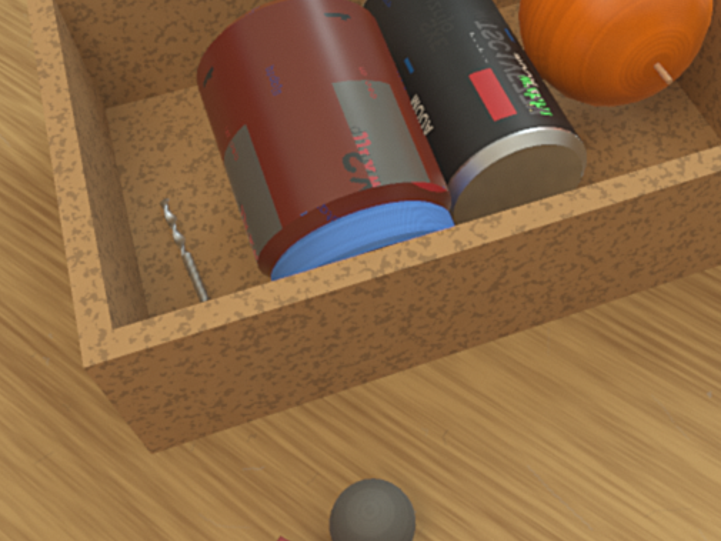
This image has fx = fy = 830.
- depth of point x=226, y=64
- Approximately 312 mm.
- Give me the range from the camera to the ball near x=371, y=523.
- The camera is 276 mm from the ball near x=371, y=523.
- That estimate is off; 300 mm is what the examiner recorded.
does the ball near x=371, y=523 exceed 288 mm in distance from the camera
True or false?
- true
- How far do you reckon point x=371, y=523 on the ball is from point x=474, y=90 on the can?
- Straight line: 186 mm.
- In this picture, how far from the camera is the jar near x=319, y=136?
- It's 316 mm away.
